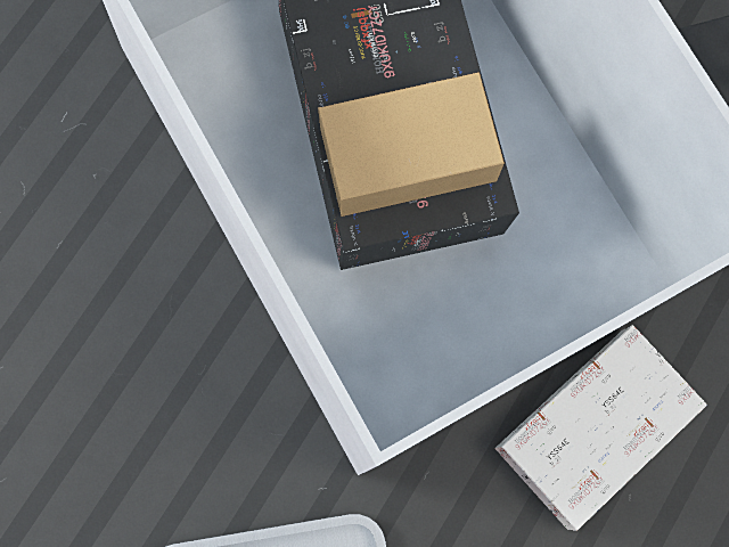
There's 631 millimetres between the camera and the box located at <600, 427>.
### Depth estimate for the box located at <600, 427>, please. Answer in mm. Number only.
631

